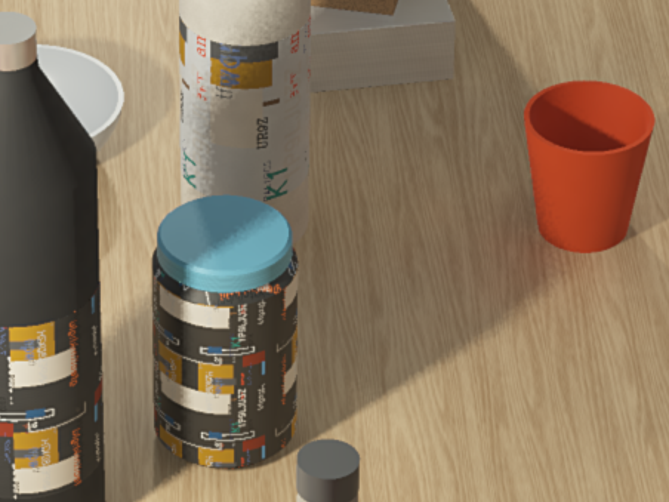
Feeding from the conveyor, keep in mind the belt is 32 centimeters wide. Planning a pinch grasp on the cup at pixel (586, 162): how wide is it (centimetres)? Around 7 centimeters.
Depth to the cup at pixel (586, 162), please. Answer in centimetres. Around 249 centimeters.
